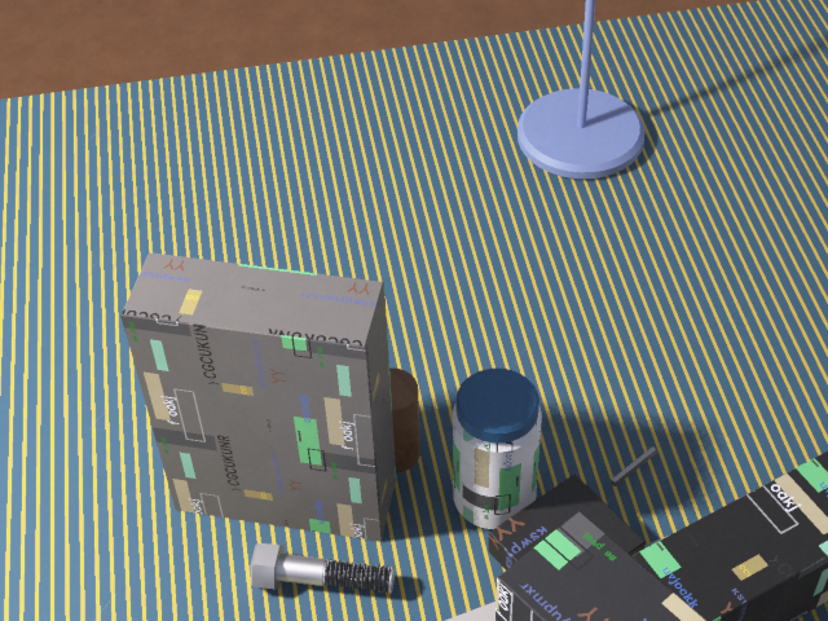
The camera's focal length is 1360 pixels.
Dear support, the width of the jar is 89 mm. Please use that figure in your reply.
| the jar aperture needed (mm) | 89 |
